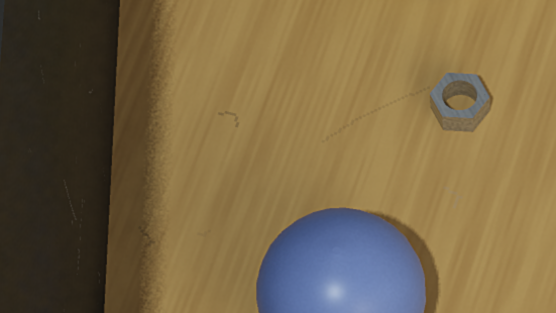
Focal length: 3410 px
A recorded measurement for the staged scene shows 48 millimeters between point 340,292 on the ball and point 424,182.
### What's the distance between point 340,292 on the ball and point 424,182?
48 millimeters

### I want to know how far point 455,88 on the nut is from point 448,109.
7 millimeters

